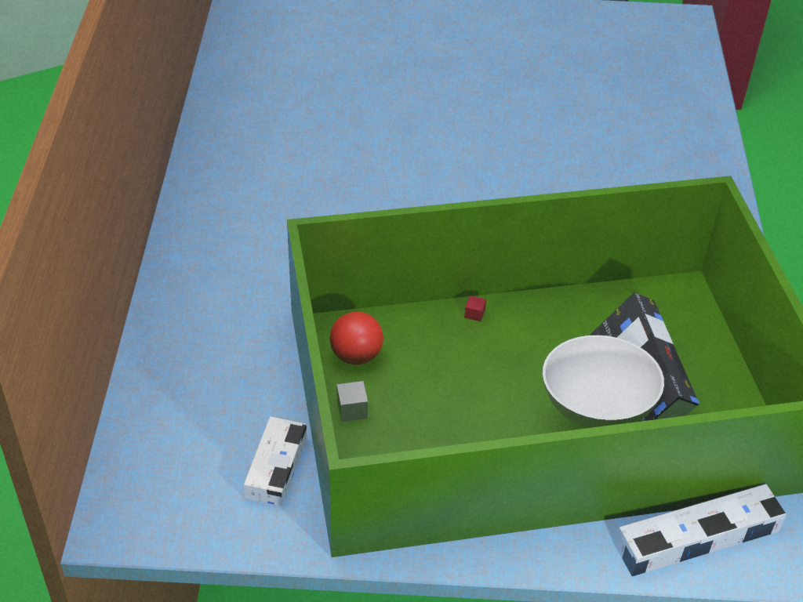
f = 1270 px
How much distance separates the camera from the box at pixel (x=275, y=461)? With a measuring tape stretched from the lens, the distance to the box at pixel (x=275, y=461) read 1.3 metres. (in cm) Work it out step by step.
Distance = 130.0 cm (as stated)
No estimate is needed, so the answer is 130.0 cm.
